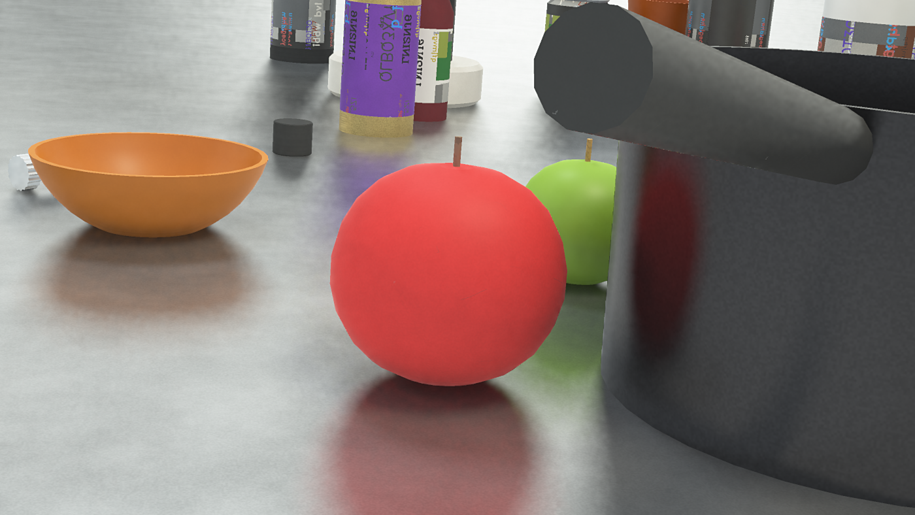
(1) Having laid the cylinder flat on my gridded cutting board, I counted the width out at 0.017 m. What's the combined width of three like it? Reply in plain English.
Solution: Going by the figure you gave, it's 0.051 m.
